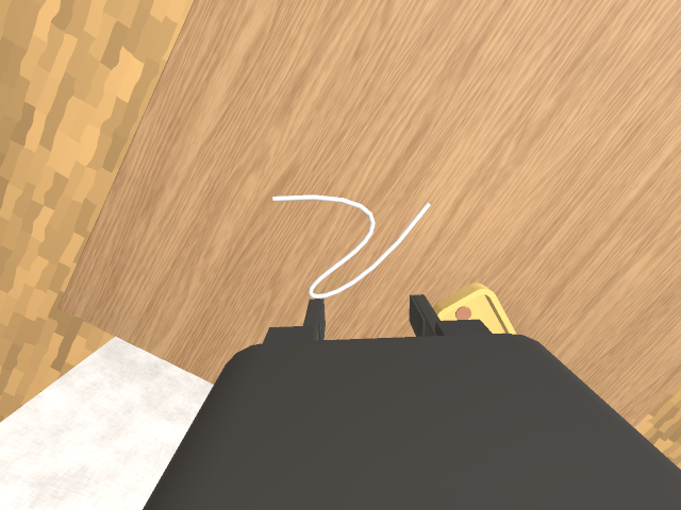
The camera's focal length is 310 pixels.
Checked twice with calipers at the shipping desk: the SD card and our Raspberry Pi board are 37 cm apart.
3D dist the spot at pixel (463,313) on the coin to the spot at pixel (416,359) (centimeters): 38
